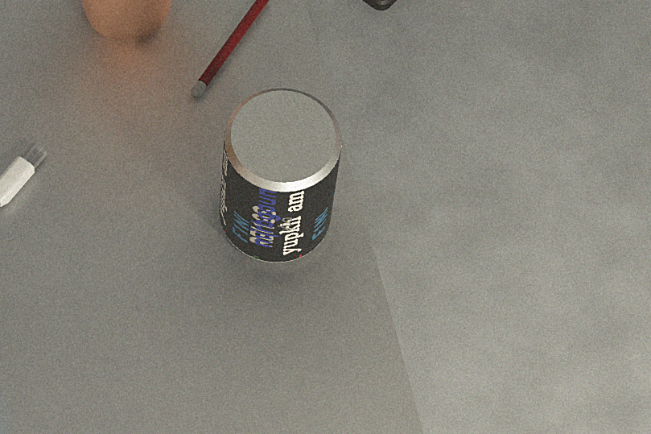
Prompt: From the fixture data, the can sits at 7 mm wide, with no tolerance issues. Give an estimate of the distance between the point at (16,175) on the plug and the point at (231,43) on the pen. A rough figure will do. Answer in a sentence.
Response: It's about 18 centimetres.

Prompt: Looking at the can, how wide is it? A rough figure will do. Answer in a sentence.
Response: That 7 mm doesn't fit this picture. I'd estimate 7 centimetres.

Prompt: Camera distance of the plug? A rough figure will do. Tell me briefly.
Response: Maybe 172 centimetres.

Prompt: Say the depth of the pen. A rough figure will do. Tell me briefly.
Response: About 177 centimetres.

